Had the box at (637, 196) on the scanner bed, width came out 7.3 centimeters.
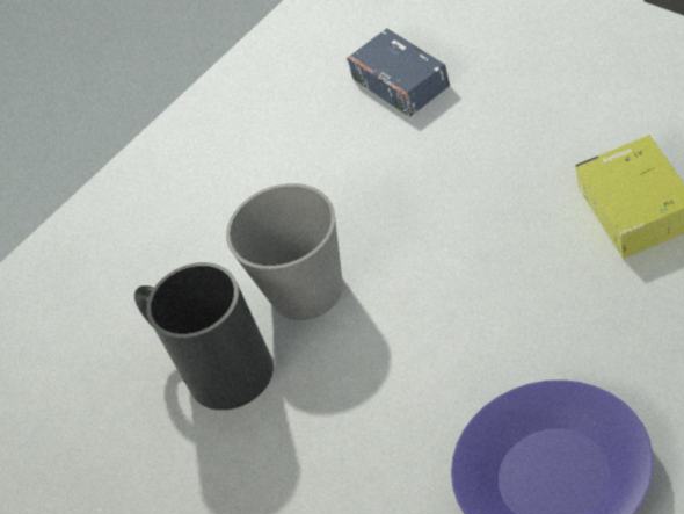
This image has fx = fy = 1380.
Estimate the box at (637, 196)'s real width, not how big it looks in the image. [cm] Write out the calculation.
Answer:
Actual span = 7.3 cm, as given
No estimate is needed, so the answer is 7.3 cm.
